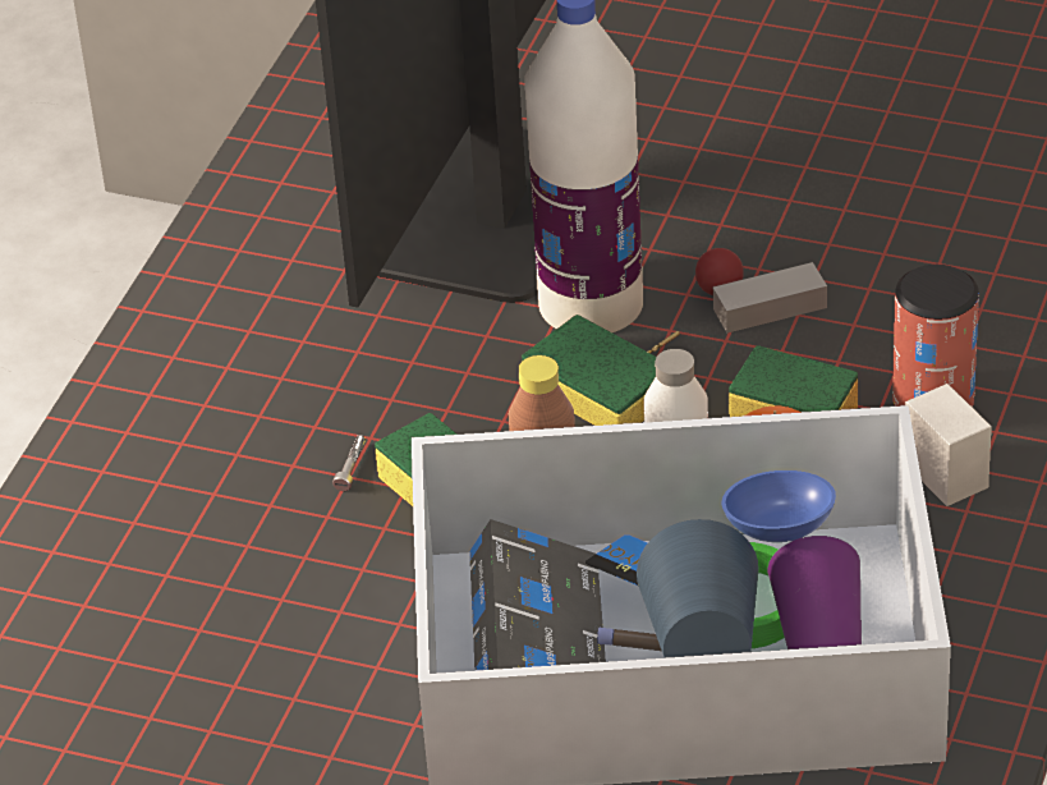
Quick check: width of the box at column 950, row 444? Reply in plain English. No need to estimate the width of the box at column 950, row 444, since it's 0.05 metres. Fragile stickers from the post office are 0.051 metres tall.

The true width of the box at column 950, row 444 is 0.05 metres.

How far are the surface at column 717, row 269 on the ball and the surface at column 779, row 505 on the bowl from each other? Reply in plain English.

Between the surface at column 717, row 269 on the ball and the surface at column 779, row 505 on the bowl, the distance is 0.28 metres.

